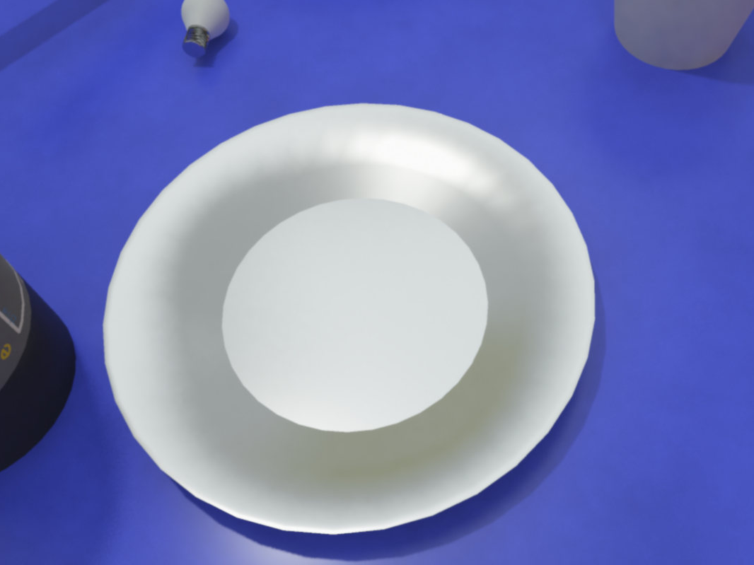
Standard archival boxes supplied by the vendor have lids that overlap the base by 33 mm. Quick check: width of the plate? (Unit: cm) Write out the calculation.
Depth ~ 31.4 cm
Endpoints: (111, 384), (587, 251)
Size in pixels = sqrt((587 - 111)**2 + (384 - 251)**2) = 494 px
Focal length ~ 780 px
True size = depth * size in pixels / focal length = 31.4 * 494 / 780 = 19.9 cm
